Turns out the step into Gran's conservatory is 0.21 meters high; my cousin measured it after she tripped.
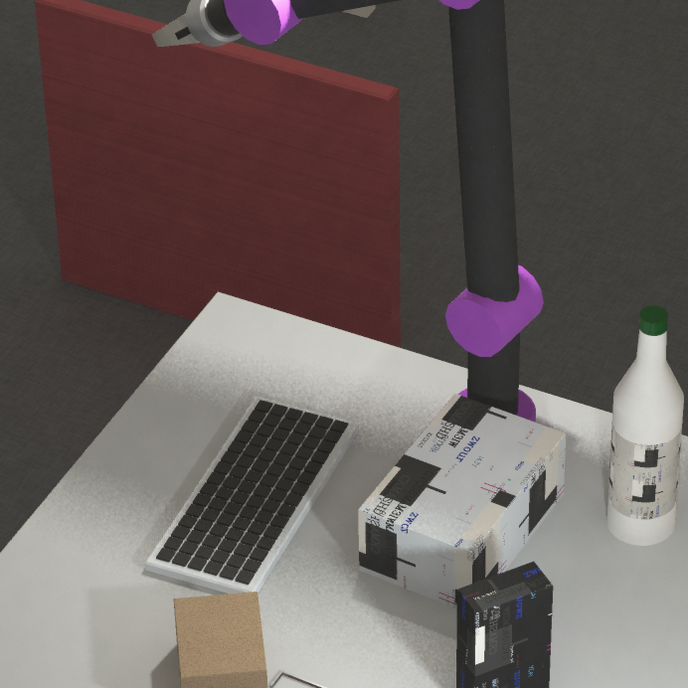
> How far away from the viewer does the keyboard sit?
Roughly 3.44 meters.
